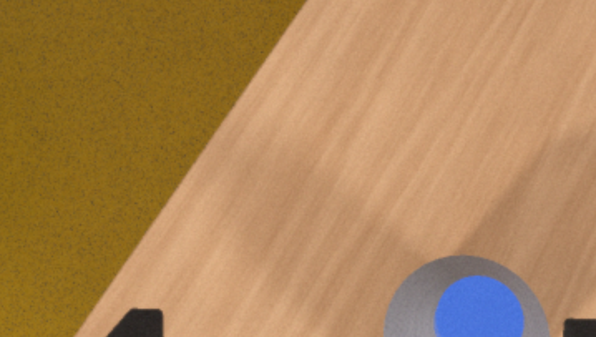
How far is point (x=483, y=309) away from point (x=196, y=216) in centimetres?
~22.5 cm
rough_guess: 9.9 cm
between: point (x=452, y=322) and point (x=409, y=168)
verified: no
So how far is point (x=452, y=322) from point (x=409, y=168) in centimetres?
Approximately 18.9 cm.
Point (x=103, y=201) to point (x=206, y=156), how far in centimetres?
Approximately 91.7 cm.
